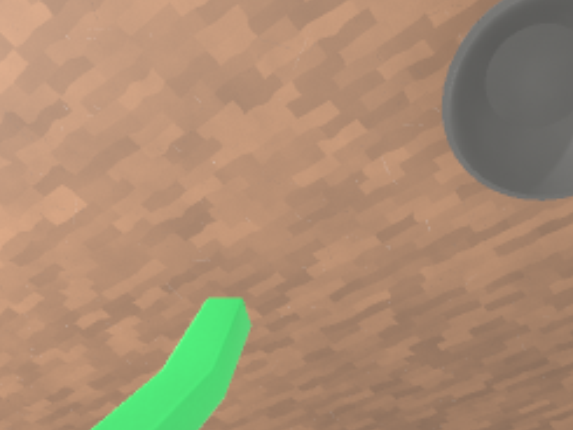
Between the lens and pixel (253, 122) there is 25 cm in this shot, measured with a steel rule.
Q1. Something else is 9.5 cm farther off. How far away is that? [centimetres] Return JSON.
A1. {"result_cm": 34.5}

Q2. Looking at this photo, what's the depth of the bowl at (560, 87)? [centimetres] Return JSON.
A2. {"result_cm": 18.7}

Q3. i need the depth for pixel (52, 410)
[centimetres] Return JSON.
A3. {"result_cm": 46.6}

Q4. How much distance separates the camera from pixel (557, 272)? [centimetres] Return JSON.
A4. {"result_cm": 25.8}

